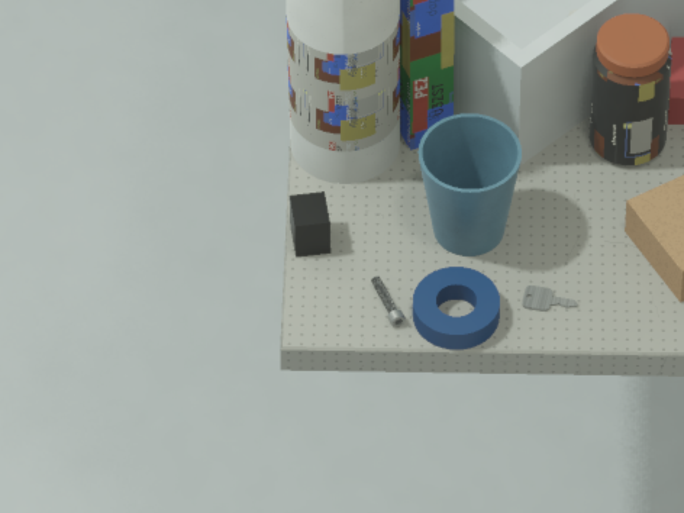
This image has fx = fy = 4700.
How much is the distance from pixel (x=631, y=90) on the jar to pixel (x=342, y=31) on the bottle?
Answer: 0.24 meters
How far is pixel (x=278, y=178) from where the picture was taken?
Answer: 4.71 meters
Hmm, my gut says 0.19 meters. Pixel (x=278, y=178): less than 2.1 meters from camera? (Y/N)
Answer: N
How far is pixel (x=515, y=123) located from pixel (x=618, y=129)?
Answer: 0.08 meters
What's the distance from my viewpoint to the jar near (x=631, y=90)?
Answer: 3.67 meters
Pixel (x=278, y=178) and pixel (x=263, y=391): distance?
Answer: 0.27 meters
